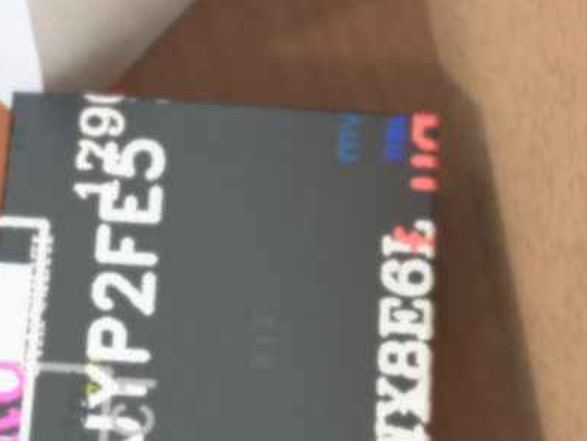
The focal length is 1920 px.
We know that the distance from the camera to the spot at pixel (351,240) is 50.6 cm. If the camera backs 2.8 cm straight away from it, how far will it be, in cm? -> 53.4
